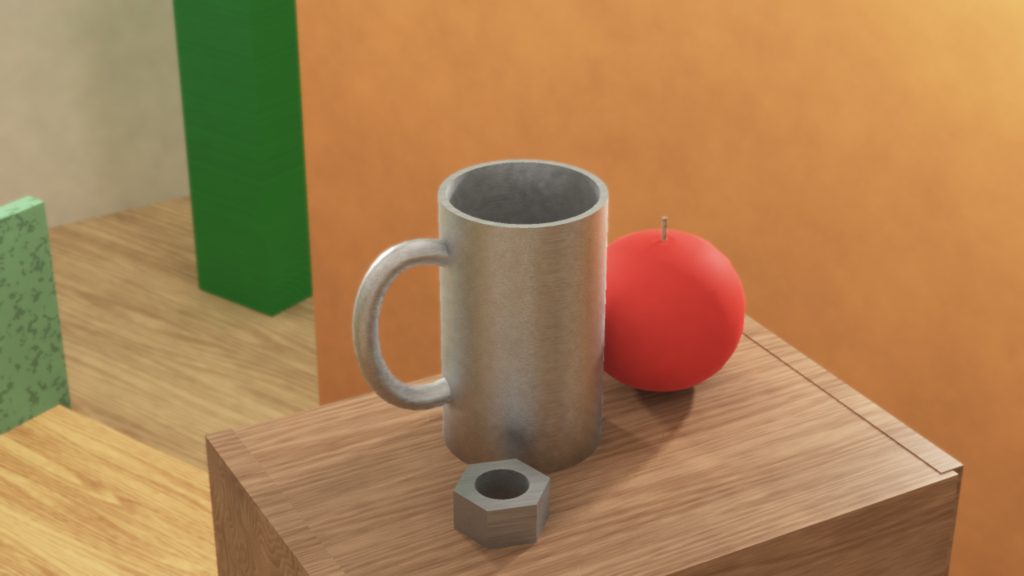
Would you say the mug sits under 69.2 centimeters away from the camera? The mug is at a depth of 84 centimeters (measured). No
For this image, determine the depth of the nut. 81.9 centimeters
